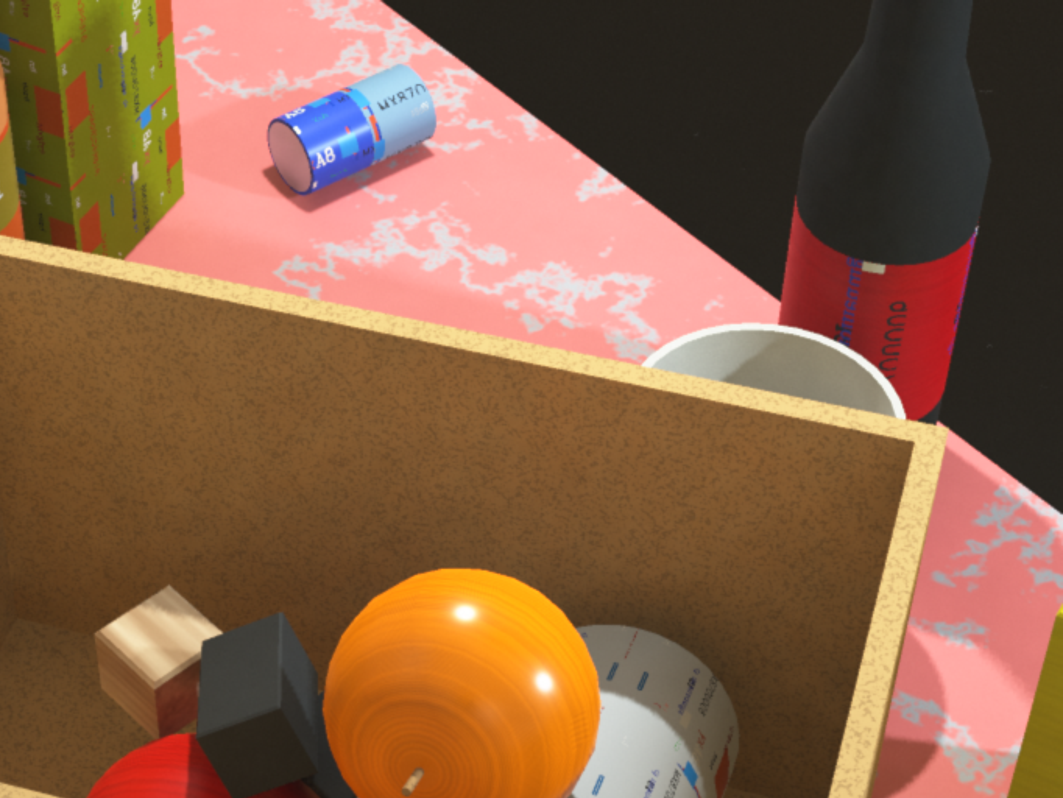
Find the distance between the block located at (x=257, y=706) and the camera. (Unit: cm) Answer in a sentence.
The z-distance from the camera to the block located at (x=257, y=706) is 74.8cm.
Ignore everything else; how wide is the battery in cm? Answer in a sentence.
The width of the battery is 3.1cm.
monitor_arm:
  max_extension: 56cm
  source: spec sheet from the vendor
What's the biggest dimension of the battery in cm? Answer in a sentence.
The span of the battery along its longest direction is 6.8cm.
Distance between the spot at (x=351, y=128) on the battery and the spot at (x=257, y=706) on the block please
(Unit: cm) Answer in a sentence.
Between the spot at (x=351, y=128) on the battery and the spot at (x=257, y=706) on the block, the distance is 38cm.
